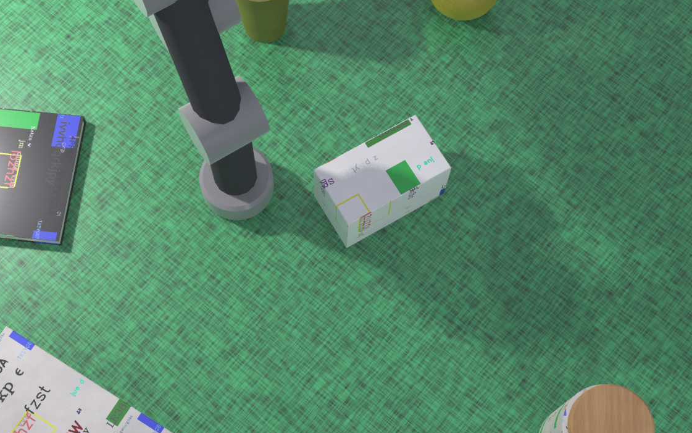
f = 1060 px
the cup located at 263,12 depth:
1115 mm
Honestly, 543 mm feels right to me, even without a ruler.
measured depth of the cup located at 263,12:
1115 mm
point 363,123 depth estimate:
1160 mm
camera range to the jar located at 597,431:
914 mm
